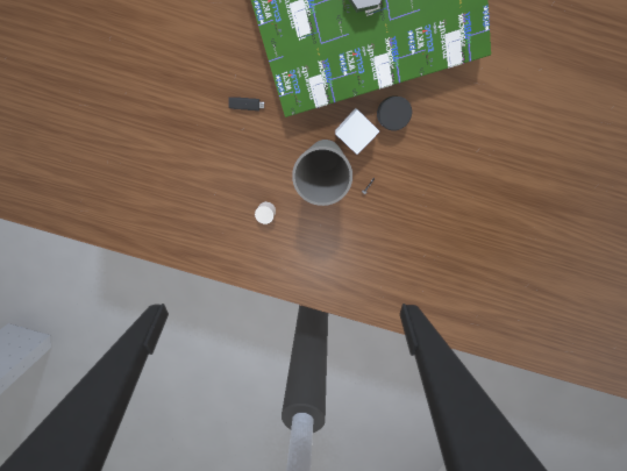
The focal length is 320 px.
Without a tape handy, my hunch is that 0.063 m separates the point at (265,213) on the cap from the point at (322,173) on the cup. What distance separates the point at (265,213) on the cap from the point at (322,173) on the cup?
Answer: 0.103 m
